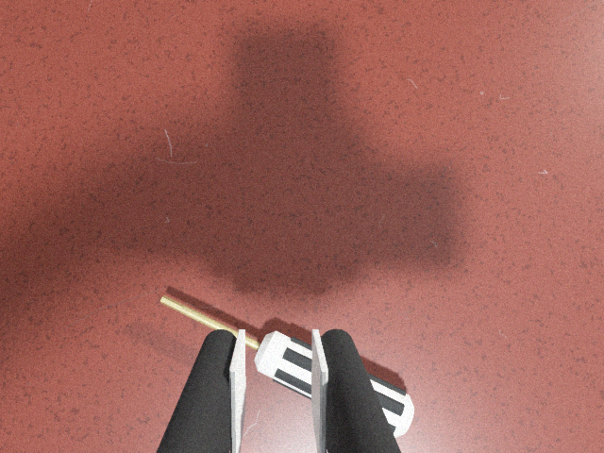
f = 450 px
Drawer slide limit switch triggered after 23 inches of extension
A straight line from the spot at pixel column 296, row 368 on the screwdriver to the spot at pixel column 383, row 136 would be 4.4 inches long.
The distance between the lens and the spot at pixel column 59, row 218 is 8.2 inches.
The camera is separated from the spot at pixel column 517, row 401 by 7.4 inches.
